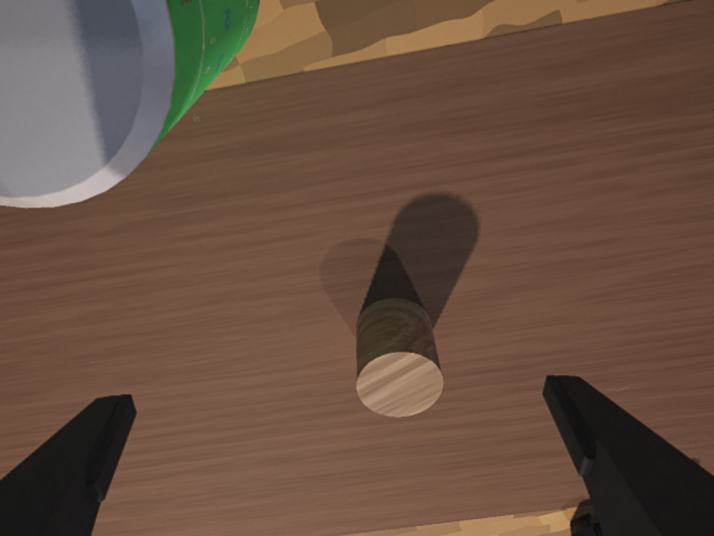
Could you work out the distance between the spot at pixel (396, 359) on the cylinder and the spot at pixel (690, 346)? 16.2 cm
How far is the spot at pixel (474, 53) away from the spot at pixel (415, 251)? 8.8 cm
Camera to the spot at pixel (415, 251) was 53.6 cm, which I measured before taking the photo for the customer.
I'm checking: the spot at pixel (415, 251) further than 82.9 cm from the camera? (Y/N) N
